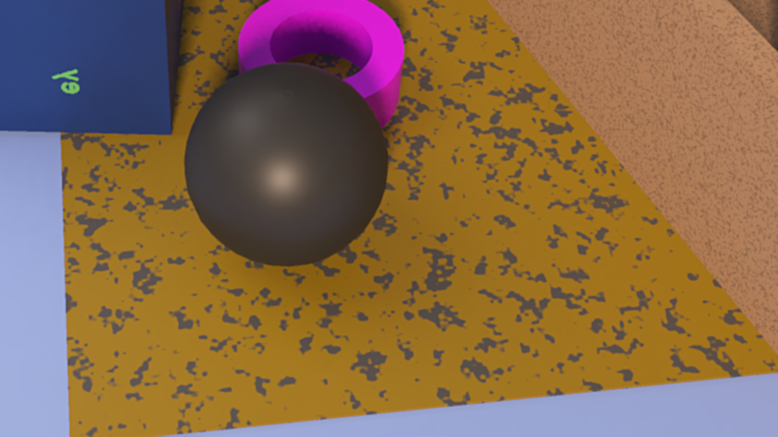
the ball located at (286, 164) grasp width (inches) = 2.2
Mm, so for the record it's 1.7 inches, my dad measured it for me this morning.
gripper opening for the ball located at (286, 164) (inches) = 1.7
